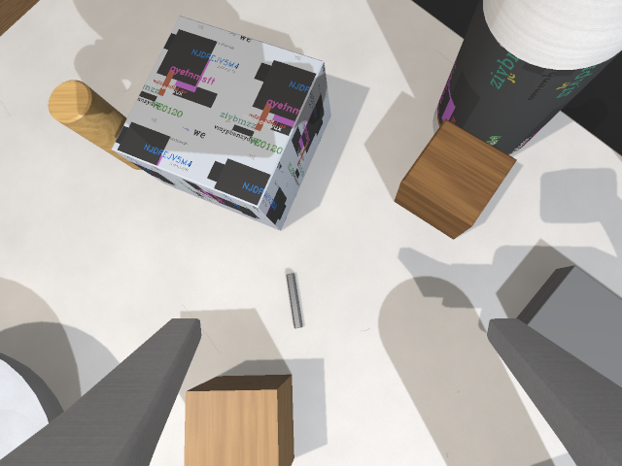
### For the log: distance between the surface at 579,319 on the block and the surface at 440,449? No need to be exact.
4 in

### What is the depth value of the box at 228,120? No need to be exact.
9 in

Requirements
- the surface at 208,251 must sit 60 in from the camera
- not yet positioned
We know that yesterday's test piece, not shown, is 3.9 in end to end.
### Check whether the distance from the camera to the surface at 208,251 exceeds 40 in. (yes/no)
no

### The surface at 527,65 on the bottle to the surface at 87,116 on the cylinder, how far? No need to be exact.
9 in

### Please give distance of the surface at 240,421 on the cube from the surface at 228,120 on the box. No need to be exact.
6 in

